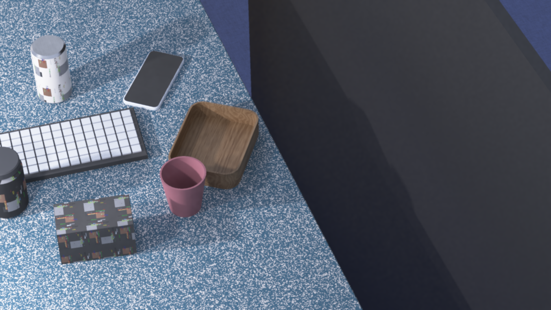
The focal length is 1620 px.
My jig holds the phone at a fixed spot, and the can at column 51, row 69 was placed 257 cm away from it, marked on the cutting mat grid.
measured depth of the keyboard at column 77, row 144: 254 cm
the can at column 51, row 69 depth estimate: 257 cm
